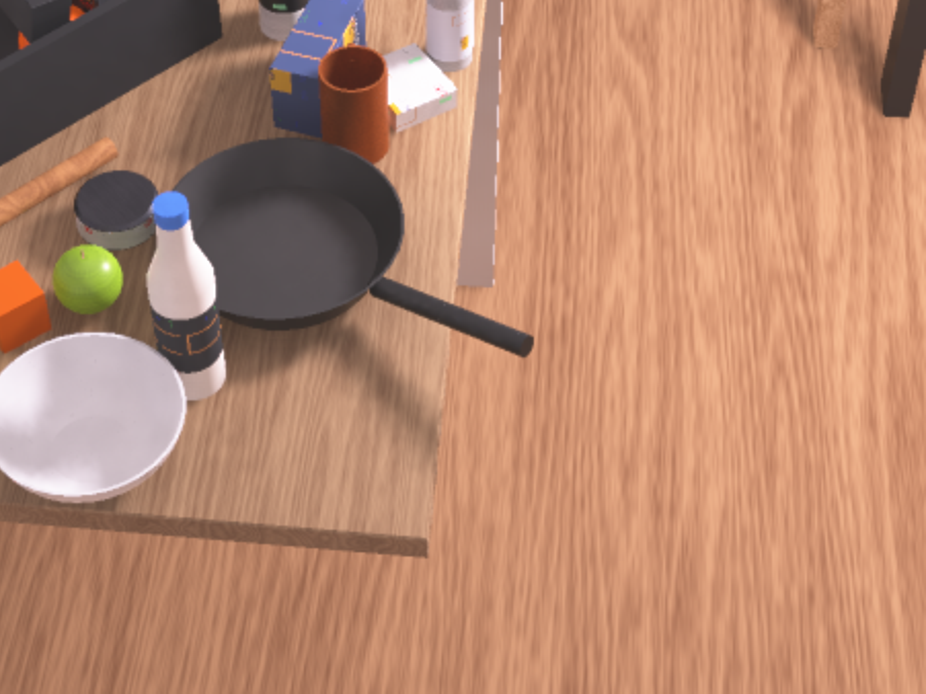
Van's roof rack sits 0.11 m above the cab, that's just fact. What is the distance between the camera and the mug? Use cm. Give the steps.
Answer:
True span ≈ 11.0 cm
Edge pixels: (352, 44), (355, 152)
Span in pixels = √((355 - 352)² + (152 - 44)²) = 108 px
Focal length ≈ 2010 px
Depth = focal length · true span / span in pixels = 2010 · 11.0 / 108 = 204.7 cm
